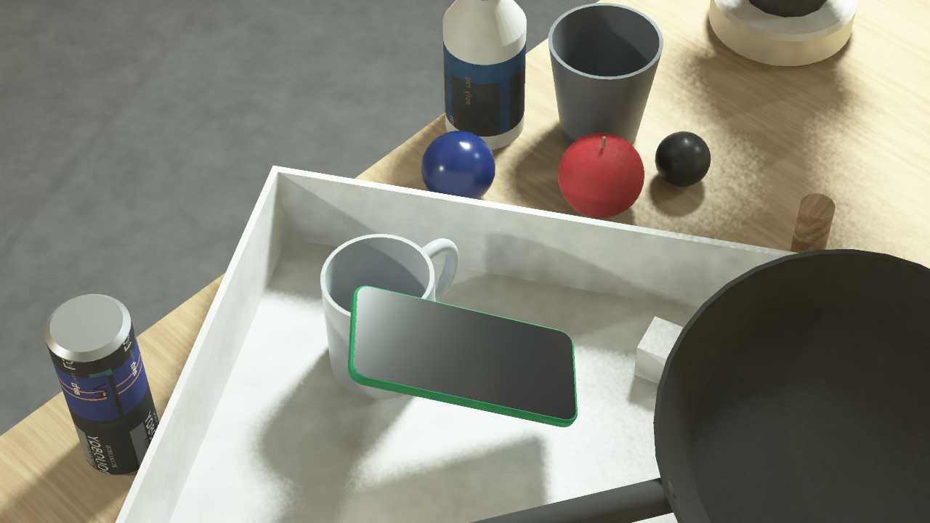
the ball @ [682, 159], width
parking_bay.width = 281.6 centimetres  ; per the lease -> Around 4.2 centimetres, I'd say.
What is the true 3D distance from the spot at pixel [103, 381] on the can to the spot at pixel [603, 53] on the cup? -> About 49.4 centimetres, straight-line.
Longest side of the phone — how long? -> Roughly 15.5 centimetres.
